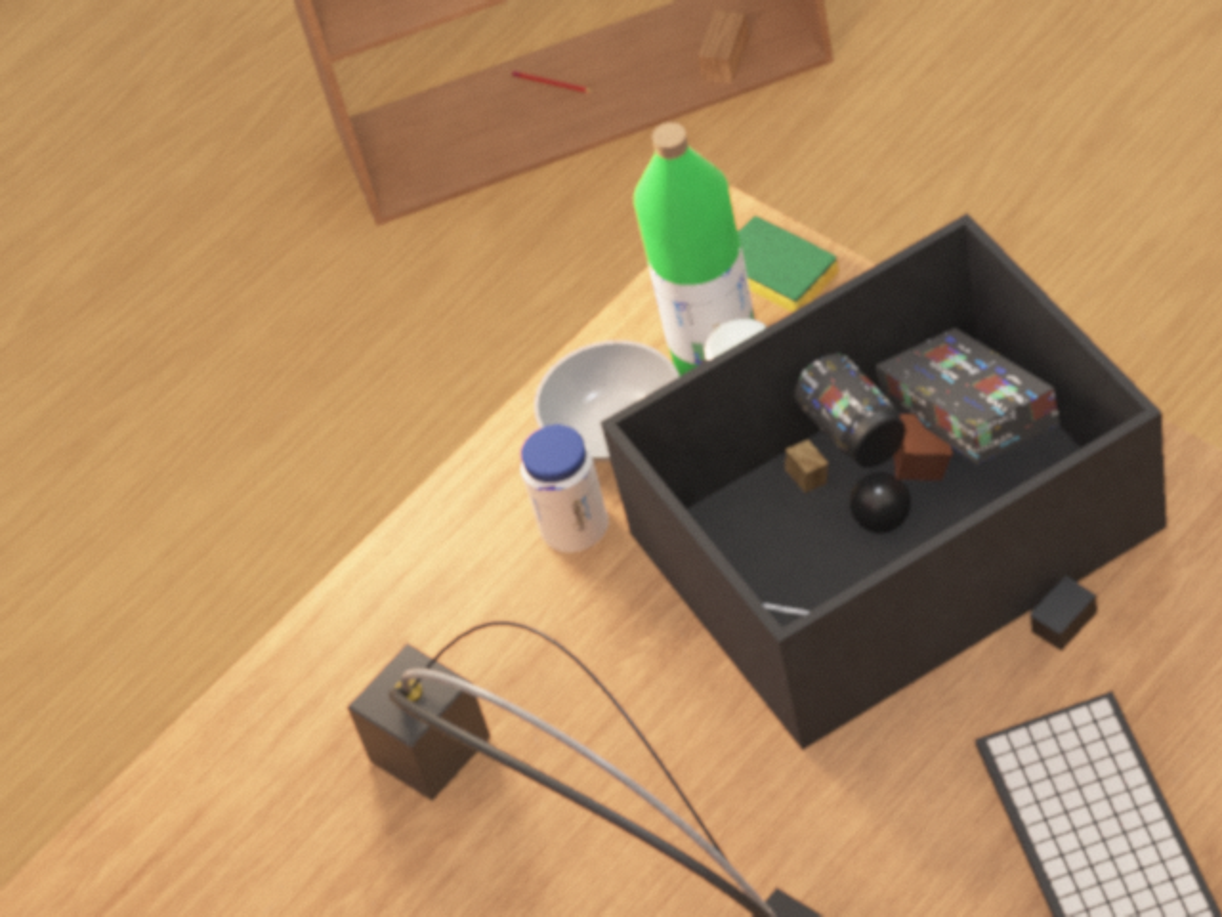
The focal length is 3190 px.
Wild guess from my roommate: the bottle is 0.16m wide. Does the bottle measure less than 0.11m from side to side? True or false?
True.
